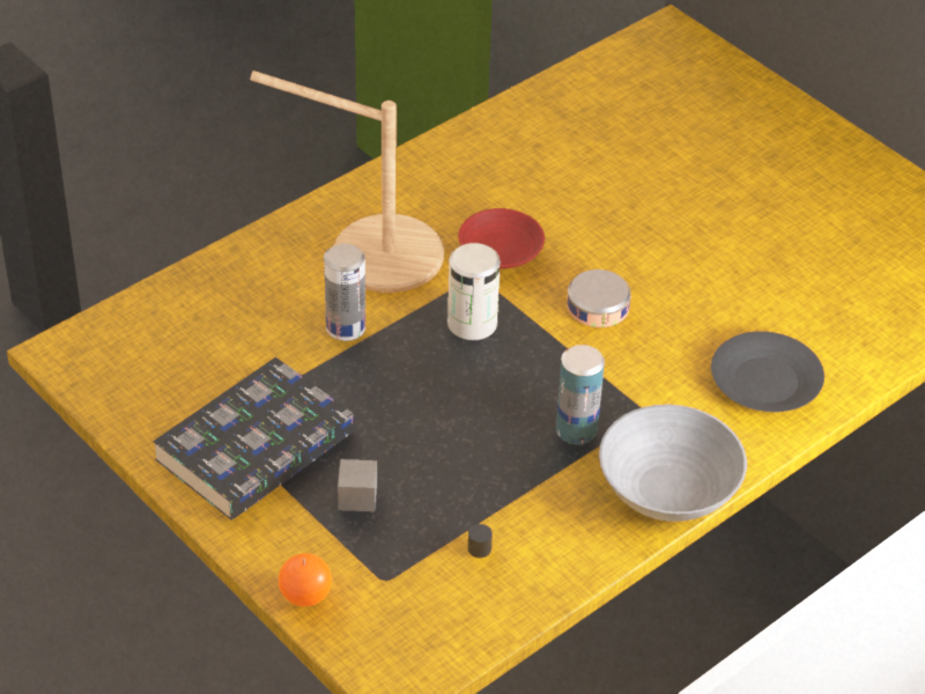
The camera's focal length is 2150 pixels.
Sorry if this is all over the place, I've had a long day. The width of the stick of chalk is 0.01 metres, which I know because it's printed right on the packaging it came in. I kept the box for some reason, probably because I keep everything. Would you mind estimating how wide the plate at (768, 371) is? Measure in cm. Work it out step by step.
Depth ≈ 281.2 cm
Edges: (711, 371), (823, 371)
Size in the image = 823 - 711 = 112 px
True size = depth * size in the image / focal length = 281.2 * 112 / 2150 = 14.6 cm
